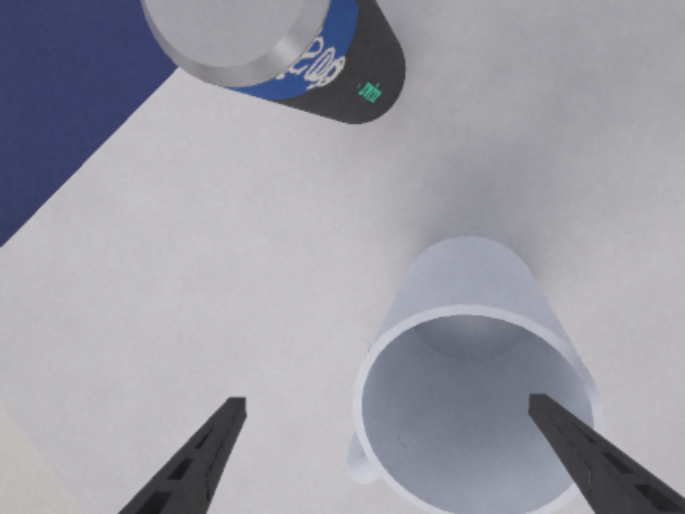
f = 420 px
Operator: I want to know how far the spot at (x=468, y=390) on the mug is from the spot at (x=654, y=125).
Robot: Somewhere around 156 mm.
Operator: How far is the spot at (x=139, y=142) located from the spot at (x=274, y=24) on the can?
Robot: Somewhere around 206 mm.
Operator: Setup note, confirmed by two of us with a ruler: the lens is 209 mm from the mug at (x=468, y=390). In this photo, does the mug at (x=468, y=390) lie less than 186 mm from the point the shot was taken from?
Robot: Nope.
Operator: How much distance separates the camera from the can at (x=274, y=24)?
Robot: The camera is 98 mm from the can at (x=274, y=24).
